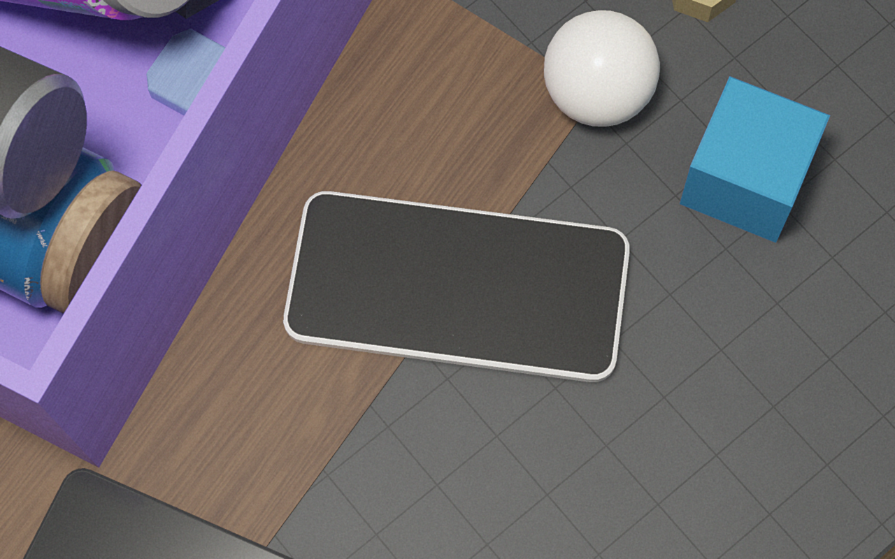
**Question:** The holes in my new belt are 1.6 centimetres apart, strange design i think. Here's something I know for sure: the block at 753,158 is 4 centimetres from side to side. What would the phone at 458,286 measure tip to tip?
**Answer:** It's 12.7 centimetres long.

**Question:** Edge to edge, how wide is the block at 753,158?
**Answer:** Using the given value, 4 centimetres.

